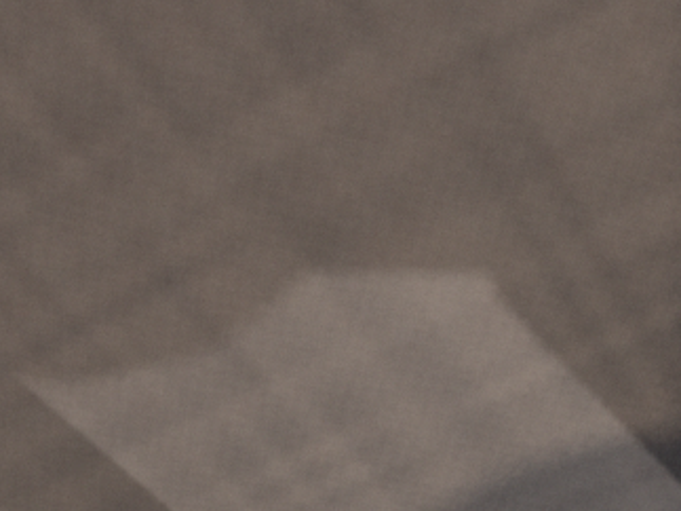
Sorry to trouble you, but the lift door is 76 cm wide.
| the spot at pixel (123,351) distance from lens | 11 cm. |
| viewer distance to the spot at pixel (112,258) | 10 cm. |
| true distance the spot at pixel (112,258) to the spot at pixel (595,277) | 5 cm. |
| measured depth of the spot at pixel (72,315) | 11 cm. |
